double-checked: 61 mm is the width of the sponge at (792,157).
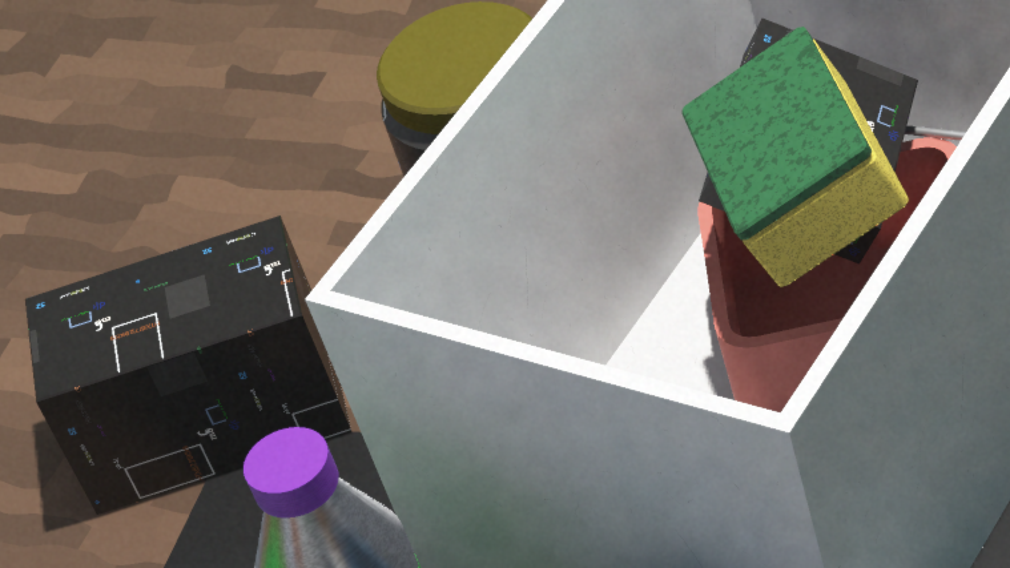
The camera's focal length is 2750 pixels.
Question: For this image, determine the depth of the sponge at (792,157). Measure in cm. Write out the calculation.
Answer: Real size = 6.1 cm (your figure)
Edges: (722, 203), (860, 111)
Size in pixels = sqrt((860 - 722)^2 + (203 - 111)^2) = 166 px
Distance = focal length * real size / size in pixels = 2750 * 6.1 / 166 = 101.1 cm
